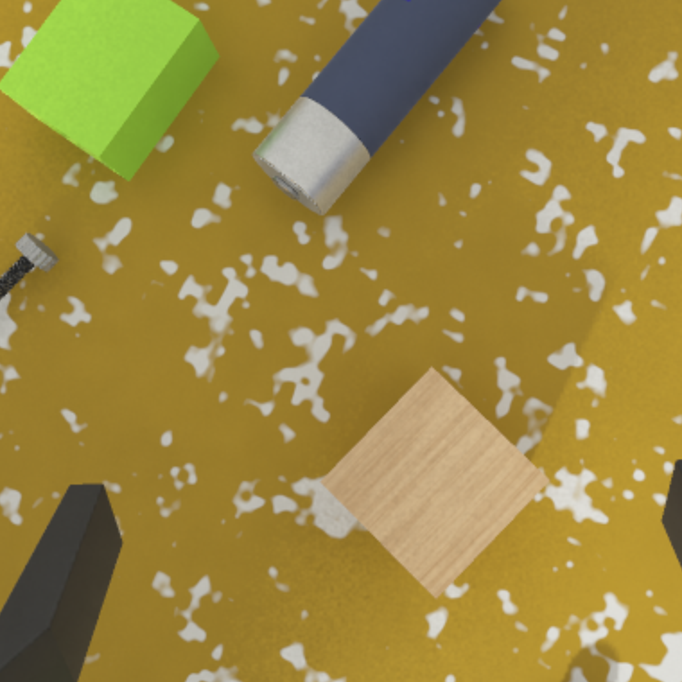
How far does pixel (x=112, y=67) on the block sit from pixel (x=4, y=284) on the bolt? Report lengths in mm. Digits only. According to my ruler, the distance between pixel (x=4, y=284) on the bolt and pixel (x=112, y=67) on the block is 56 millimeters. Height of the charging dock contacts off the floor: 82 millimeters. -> 56
